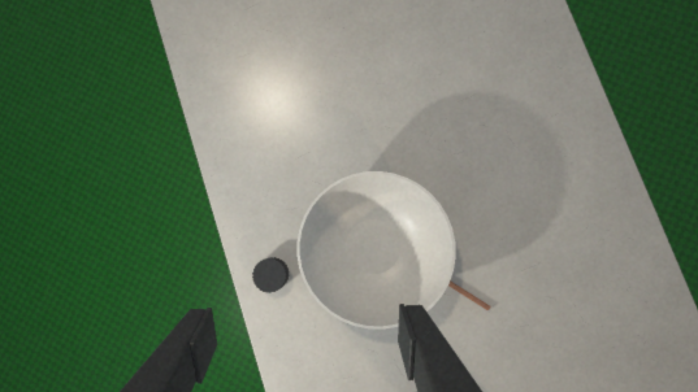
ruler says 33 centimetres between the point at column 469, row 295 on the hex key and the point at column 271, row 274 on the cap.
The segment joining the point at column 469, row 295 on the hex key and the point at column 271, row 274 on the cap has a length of 33 centimetres.
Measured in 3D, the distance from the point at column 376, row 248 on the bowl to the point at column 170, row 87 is 157.6 centimetres.
